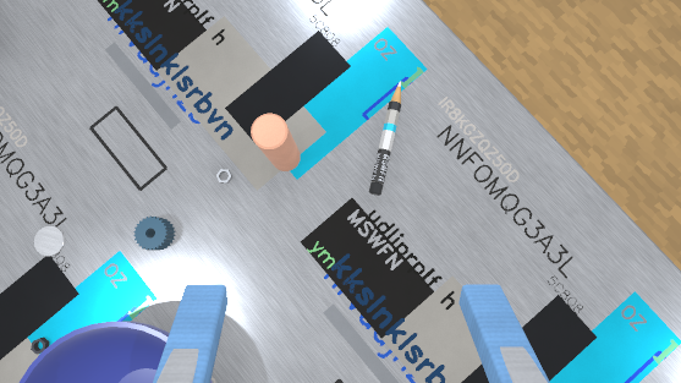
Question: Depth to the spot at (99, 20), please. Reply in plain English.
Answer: It's roughly 374 mm from the lens.

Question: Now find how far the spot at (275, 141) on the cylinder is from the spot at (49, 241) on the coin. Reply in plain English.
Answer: Around 197 mm, point to point.

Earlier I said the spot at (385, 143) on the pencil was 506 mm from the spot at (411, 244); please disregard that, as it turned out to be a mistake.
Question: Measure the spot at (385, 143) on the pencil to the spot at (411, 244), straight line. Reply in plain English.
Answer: Just about 73 mm.

